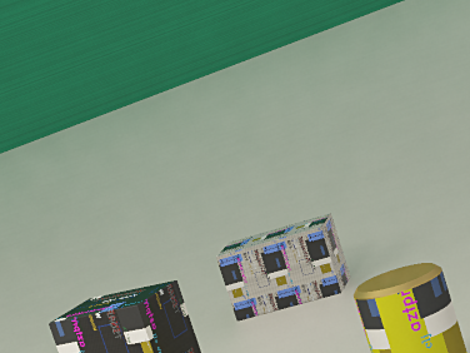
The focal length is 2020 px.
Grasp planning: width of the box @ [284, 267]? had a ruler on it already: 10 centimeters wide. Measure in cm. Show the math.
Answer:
Actual size ~ 10.0 cm (from the question)
Answer: 10.0 cm
